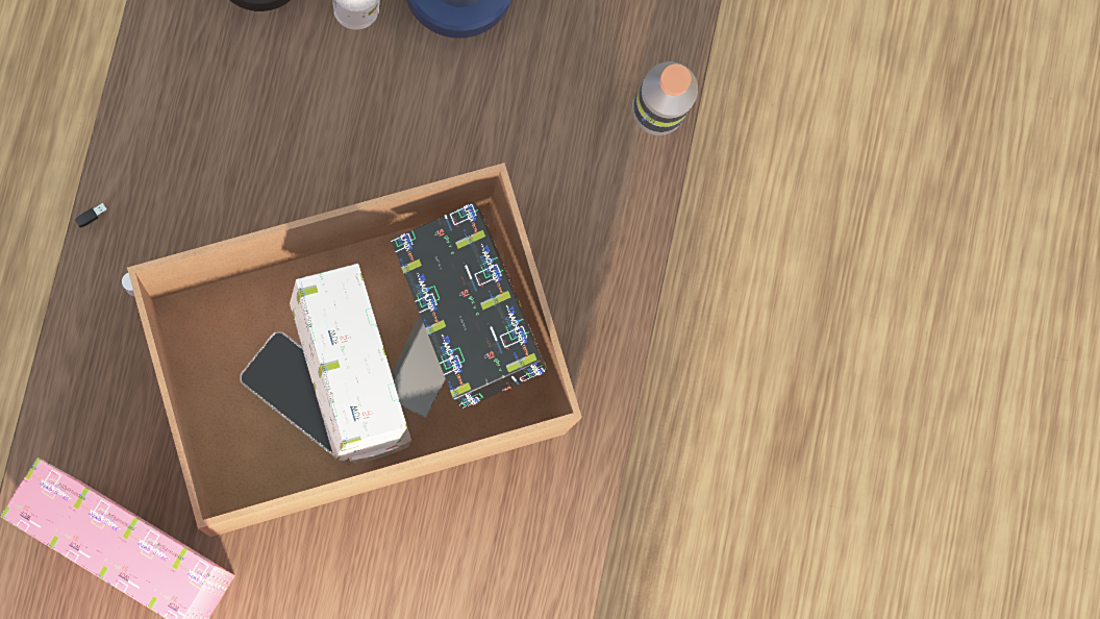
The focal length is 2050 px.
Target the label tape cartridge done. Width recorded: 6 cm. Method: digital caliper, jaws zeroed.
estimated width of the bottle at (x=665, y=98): 6 cm.
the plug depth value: 214 cm.
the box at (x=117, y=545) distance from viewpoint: 181 cm.
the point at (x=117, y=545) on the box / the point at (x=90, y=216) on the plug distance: 46 cm.
